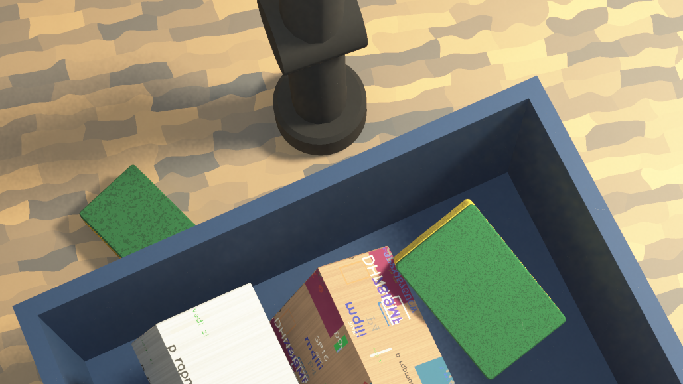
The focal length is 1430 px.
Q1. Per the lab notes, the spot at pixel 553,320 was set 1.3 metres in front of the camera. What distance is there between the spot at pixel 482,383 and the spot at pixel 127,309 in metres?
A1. 0.375

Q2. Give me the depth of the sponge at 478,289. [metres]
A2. 1.294

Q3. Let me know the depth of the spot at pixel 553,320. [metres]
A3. 1.3

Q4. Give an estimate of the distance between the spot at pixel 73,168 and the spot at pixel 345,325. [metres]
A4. 0.436

